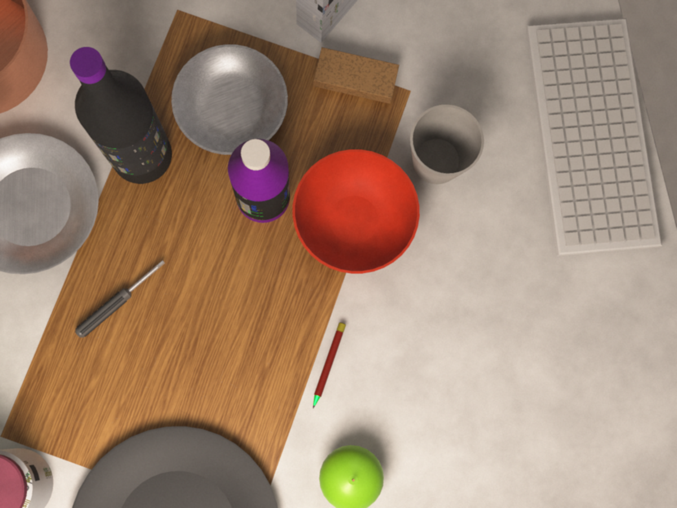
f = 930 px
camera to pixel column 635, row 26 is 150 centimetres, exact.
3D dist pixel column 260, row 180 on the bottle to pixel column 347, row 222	13.4 centimetres
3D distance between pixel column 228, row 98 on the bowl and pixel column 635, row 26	88.7 centimetres
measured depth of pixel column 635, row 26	150 centimetres
